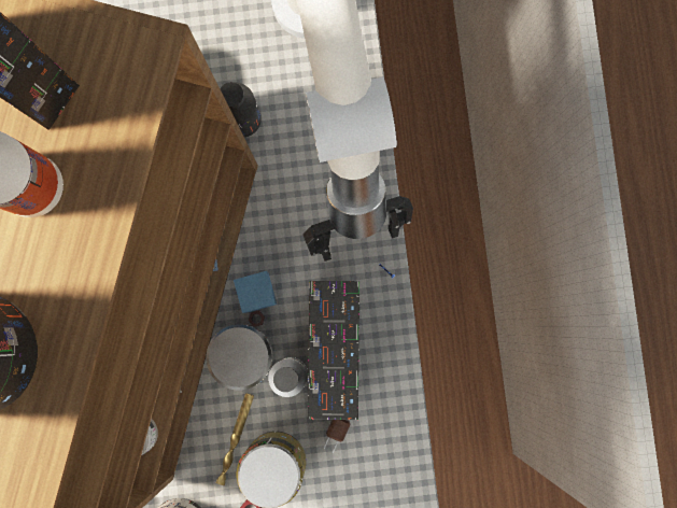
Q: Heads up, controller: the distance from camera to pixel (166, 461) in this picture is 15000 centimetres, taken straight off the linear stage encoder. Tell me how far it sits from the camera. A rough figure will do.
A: That 15000 centimetres doesn't fit this picture. I'd estimate 143 centimetres.
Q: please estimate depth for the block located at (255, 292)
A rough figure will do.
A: around 141 centimetres
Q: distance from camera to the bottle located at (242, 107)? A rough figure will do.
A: around 134 centimetres
